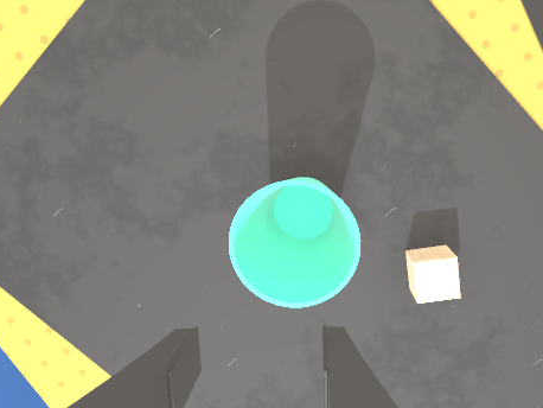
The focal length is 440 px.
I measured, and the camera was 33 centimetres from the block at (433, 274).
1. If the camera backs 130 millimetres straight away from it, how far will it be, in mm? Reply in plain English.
That would be 460 millimetres.
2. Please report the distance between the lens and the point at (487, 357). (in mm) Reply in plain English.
That's 373 millimetres.
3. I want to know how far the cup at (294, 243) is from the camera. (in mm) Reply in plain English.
357 millimetres.
